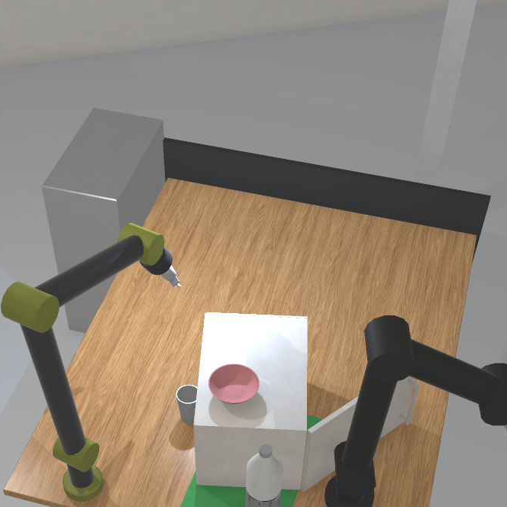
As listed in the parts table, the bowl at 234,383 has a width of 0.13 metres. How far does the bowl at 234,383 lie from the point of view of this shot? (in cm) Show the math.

True span = 13.0 cm (your figure)
Endpoints: (208, 383), (259, 383)
Span in pixels = 259 - 208 = 51 px
Focal length ≈ 920 px
Distance = focal length * true span / span in pixels = 920 * 13.0 / 51 = 234.5 cm
